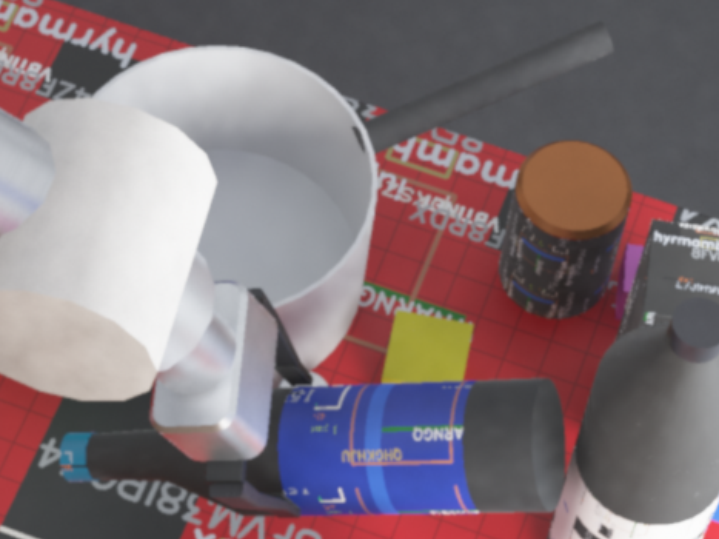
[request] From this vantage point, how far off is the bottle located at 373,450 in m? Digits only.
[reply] 1.34
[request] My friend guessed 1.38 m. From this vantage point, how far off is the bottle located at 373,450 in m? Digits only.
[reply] 1.34
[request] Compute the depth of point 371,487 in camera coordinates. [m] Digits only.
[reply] 1.34
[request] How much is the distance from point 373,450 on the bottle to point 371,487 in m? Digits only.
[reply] 0.02
